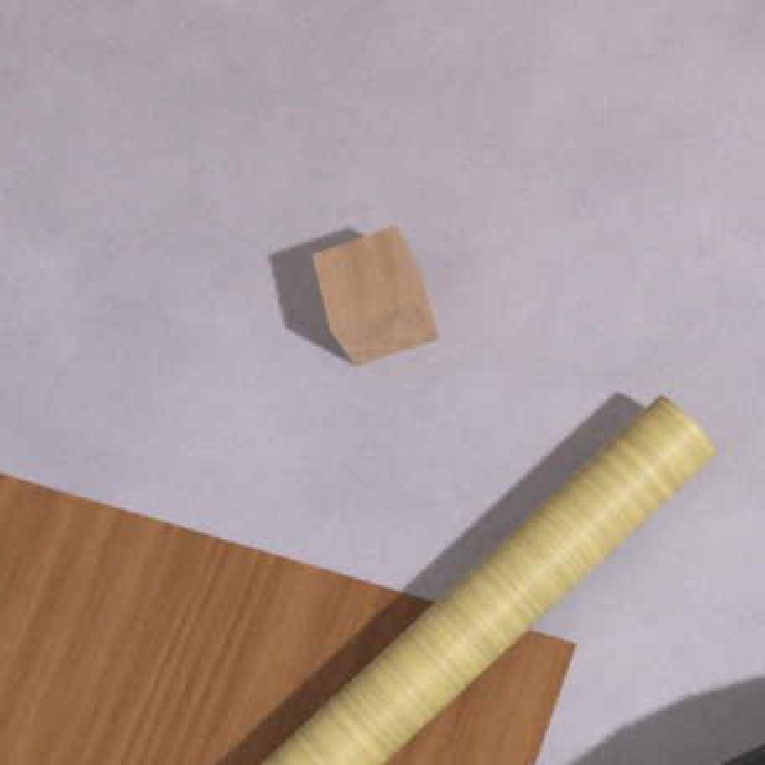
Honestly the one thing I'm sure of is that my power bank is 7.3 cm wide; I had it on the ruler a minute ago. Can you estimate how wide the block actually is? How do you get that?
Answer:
Depth ≈ 66.1 cm
Edges: (326, 312), (422, 281)
Size in pixels = √((422 − 326)² + (312 − 281)²) = 101 px
Focal length ≈ 2020 px
Real size = depth × size in pixels / focal length = 66.1 × 101 / 2020 = 3.3 cm
